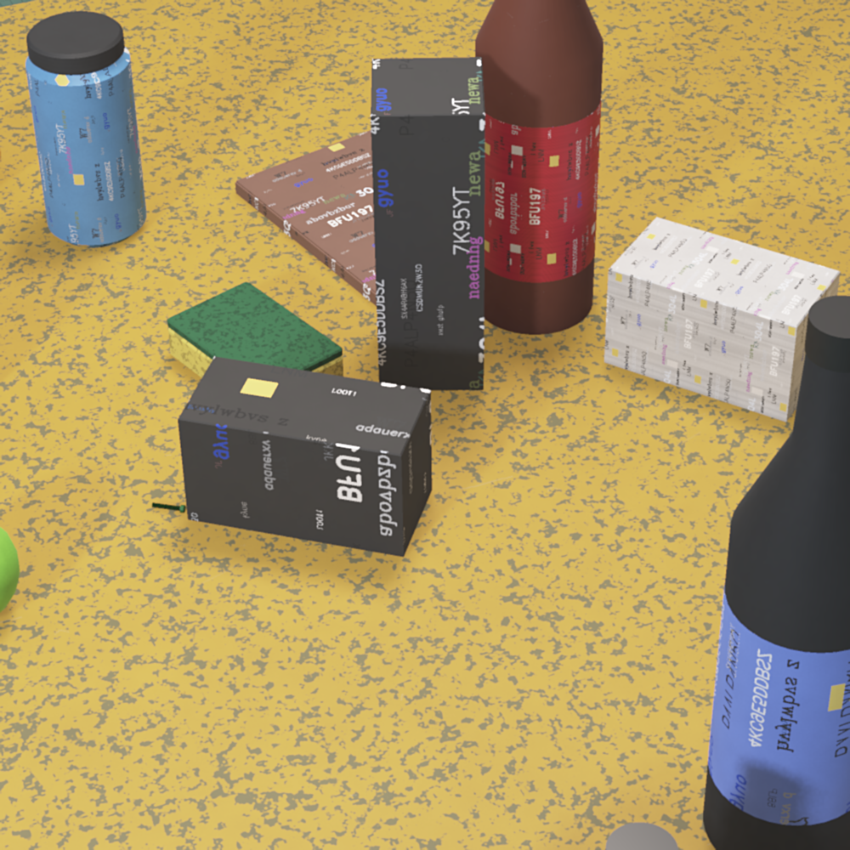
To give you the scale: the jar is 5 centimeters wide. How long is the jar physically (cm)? approximately 12 centimeters
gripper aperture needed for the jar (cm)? 5 centimeters
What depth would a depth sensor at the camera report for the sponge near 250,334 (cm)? approximately 105 centimeters
